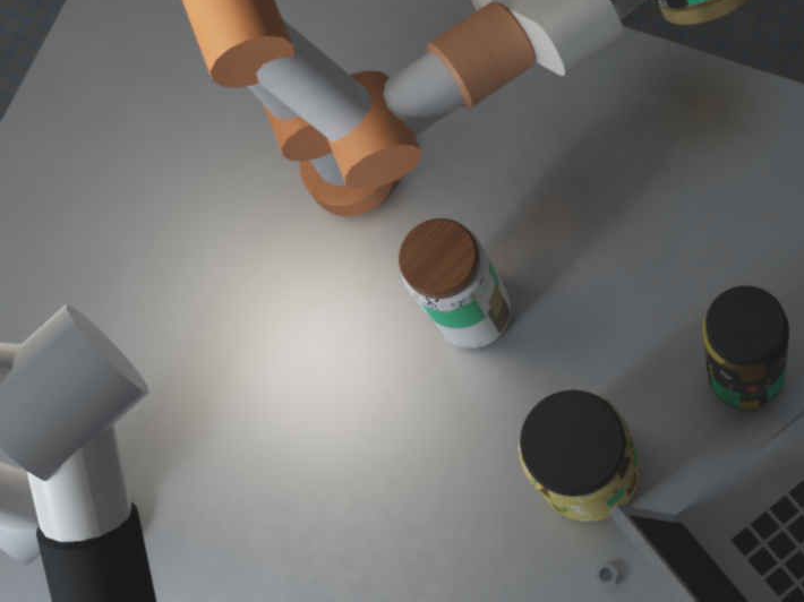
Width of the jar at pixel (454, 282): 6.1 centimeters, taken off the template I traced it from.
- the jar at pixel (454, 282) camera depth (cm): 108.2
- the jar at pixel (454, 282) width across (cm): 6.1
